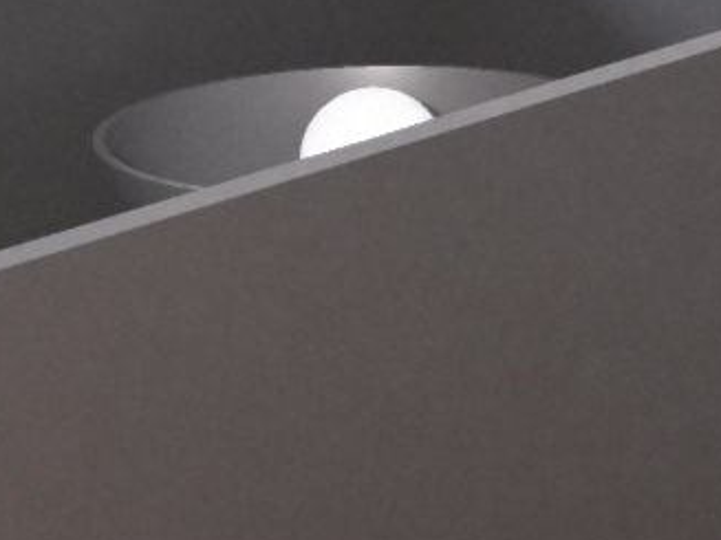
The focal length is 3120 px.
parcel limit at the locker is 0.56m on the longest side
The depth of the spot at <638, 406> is 0.76m.
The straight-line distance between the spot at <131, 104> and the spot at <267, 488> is 0.18m.
